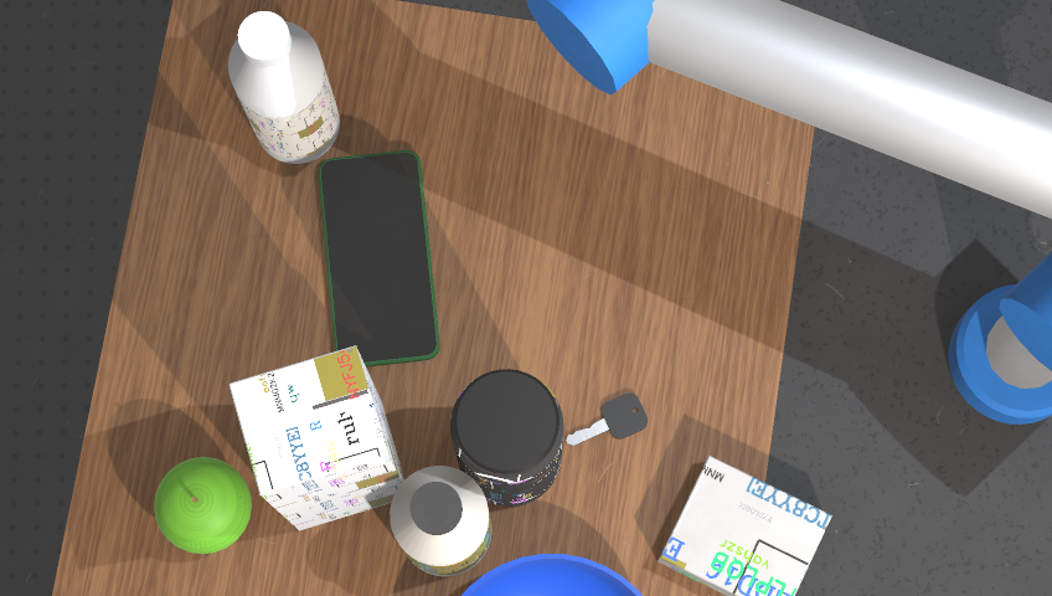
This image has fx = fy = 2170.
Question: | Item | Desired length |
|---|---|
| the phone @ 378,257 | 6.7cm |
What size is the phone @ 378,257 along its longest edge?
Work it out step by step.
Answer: Depth ≈ 141.6 cm
Endpoints: (367, 154), (389, 363)
Apparent size = √((389 - 367)² + (363 - 154)²) = 210 px
True size = depth · apparent size / focal length = 141.6 · 210 / 2170 = 13.7 cm
